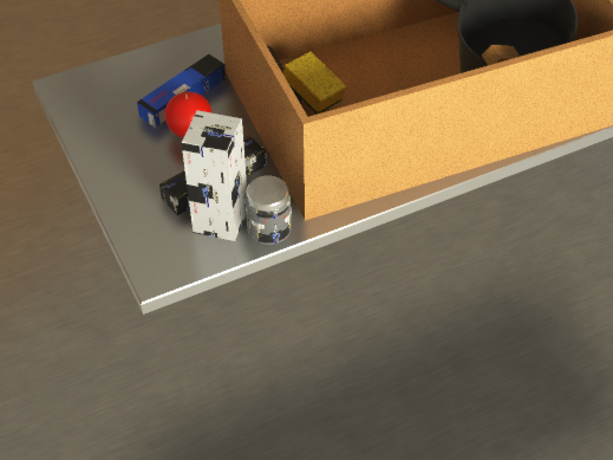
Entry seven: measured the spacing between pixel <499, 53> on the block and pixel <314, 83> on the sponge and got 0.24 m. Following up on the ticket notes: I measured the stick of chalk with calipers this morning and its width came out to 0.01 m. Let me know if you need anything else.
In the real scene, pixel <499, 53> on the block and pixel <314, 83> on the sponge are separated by 0.24 m, point to point.
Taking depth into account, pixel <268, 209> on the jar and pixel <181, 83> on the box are 0.29 m apart.
